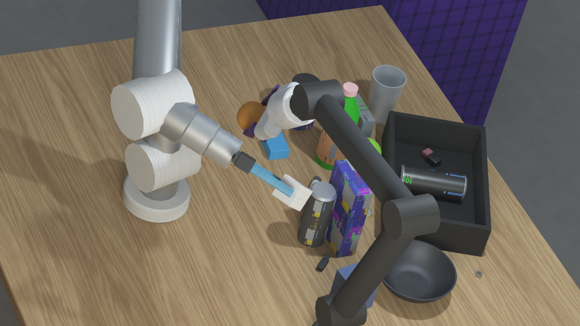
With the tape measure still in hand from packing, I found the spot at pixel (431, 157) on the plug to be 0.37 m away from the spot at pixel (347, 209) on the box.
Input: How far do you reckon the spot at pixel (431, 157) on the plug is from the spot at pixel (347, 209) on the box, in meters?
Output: 0.37 m.
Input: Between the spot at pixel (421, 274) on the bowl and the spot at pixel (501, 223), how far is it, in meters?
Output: 0.25 m.
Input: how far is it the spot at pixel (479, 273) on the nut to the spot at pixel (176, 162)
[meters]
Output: 0.63 m.
